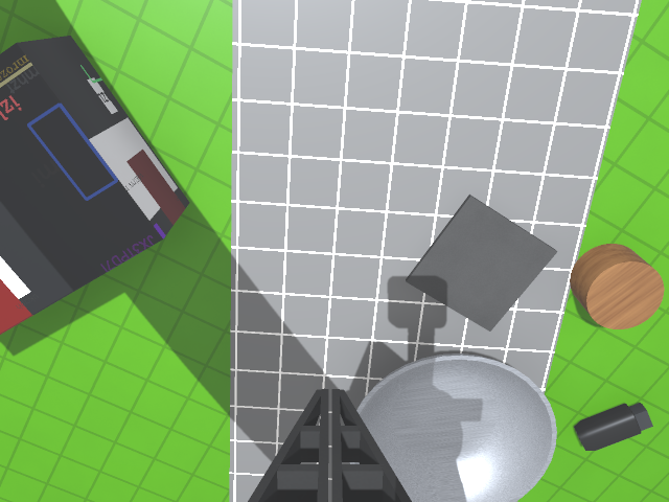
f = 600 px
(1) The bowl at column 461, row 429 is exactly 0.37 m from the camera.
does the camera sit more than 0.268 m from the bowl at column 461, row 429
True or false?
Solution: true
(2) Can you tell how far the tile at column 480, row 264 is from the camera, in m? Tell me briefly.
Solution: That's 0.328 m.
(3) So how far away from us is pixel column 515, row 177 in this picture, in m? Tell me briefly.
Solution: The camera is 0.312 m from pixel column 515, row 177.
